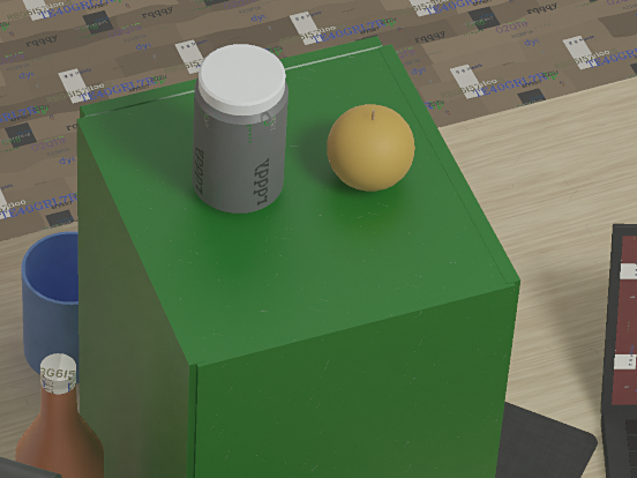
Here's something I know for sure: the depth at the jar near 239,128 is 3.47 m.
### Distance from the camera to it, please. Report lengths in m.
3.47 m

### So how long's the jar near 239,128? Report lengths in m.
0.17 m

